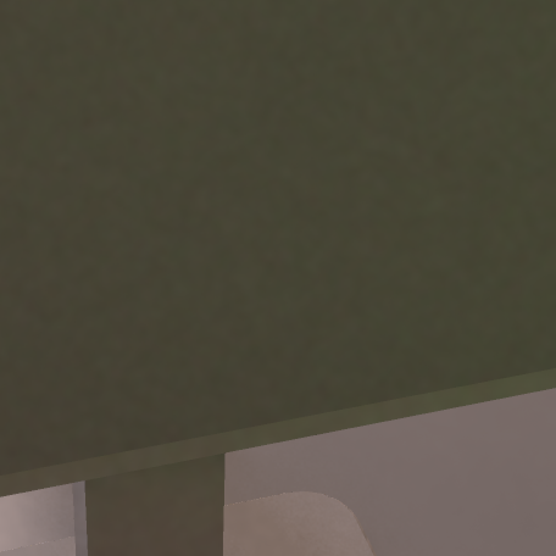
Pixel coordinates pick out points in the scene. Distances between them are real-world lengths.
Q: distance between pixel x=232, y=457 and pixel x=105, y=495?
0.183 m.
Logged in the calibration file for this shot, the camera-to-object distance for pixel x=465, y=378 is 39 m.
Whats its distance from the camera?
I think there's been a mix-up: it looks like 0.628 m, not 39 m.
